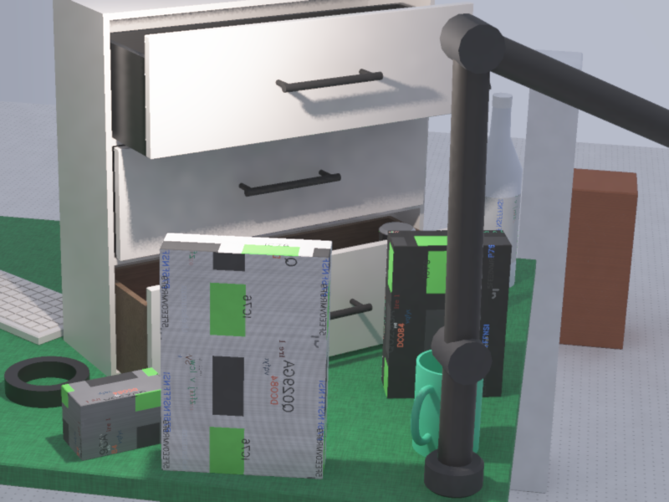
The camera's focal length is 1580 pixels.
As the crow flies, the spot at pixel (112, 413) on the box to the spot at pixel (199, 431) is 0.1 meters.
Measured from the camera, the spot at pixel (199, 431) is 1.8 meters away.
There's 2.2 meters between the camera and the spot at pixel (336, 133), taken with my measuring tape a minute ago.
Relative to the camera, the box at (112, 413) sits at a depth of 1.9 meters.
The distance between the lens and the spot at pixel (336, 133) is 2.2 meters.
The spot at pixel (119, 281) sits 2.2 meters from the camera.
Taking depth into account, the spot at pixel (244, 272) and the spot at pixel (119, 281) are 0.4 meters apart.
